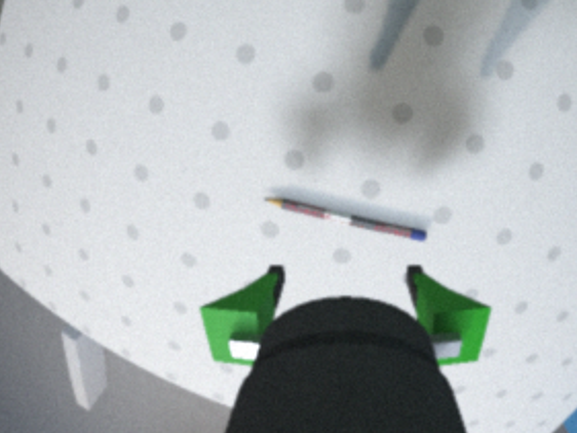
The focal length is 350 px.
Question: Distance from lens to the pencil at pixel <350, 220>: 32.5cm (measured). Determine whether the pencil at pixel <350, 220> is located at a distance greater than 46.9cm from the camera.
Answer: No

